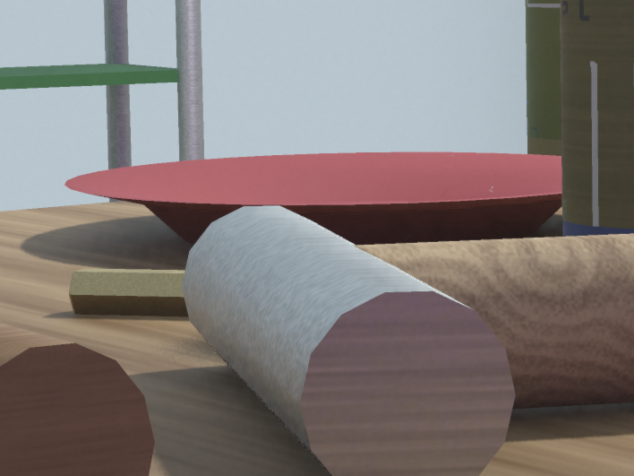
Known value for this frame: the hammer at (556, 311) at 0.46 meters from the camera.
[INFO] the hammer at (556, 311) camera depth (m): 0.46
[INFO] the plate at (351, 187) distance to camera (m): 0.86
